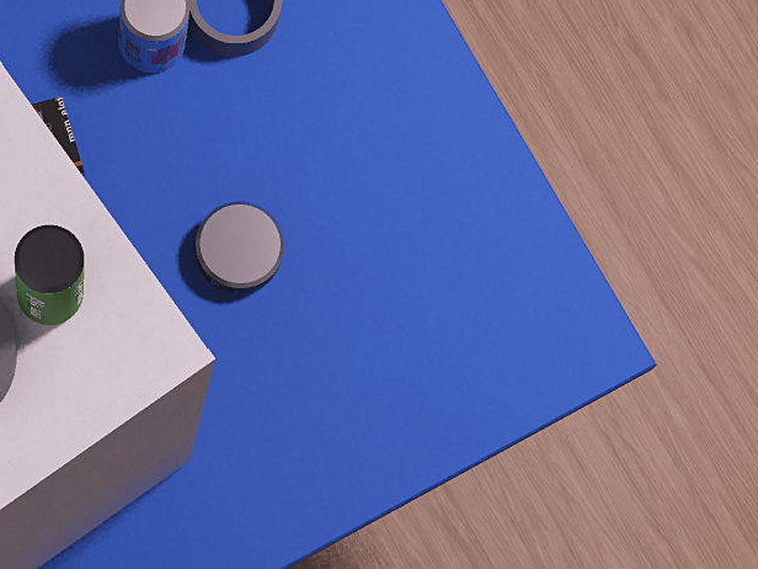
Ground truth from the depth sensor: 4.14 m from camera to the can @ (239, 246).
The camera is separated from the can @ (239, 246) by 4.14 m.
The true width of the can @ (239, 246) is 0.11 m.
